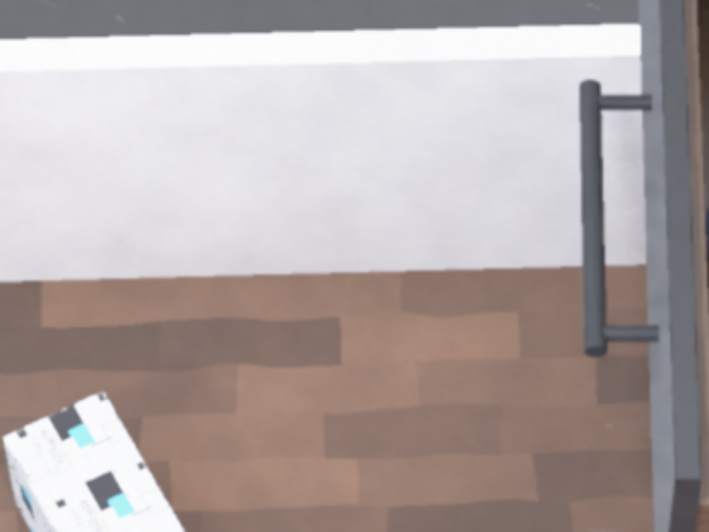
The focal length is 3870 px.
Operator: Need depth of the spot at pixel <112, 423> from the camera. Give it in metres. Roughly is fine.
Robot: 2.2 meters
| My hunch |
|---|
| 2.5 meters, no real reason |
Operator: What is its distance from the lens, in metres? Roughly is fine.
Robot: 2.2 meters
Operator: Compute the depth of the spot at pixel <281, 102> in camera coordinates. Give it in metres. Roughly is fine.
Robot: 2.2 meters
